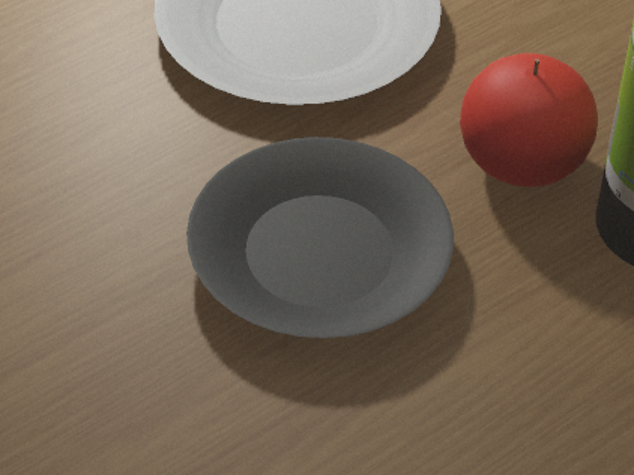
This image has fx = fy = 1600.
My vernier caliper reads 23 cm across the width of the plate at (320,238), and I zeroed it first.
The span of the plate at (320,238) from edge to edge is 23 cm.
